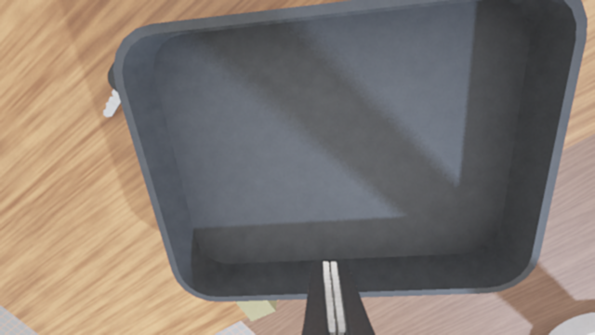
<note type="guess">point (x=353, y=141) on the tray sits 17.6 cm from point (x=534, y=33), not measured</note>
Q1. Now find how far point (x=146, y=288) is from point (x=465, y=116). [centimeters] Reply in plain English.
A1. Around 33.2 cm.

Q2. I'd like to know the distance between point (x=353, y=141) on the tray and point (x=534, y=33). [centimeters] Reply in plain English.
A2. ~13.7 cm

